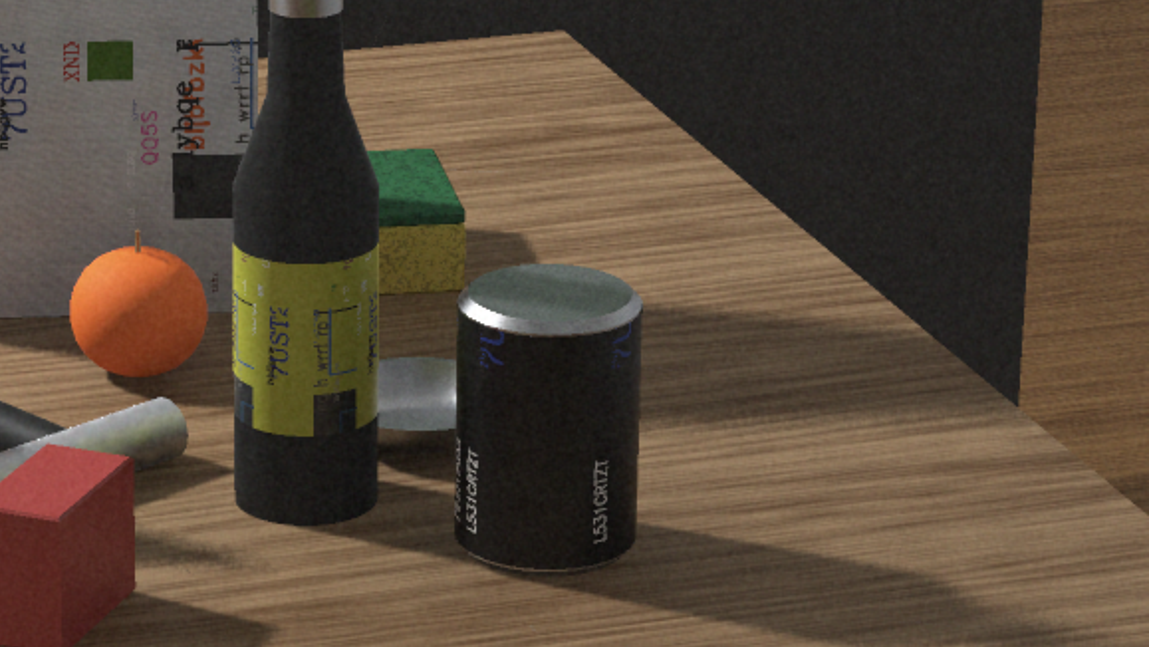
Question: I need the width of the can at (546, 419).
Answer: 0.07 m

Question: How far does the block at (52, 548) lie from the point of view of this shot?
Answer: 1.76 m

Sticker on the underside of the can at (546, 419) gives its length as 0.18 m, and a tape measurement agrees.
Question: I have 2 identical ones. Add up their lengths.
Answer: 0.36 m

